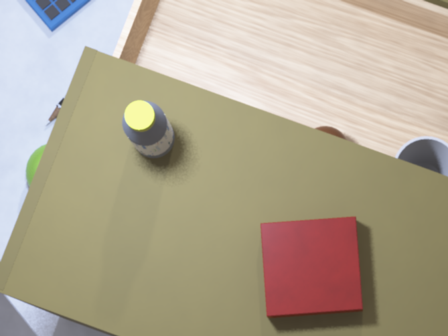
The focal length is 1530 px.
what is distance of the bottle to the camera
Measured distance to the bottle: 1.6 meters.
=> 1.6 meters.
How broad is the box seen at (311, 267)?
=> 0.1 meters.
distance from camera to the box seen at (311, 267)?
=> 1.67 meters.
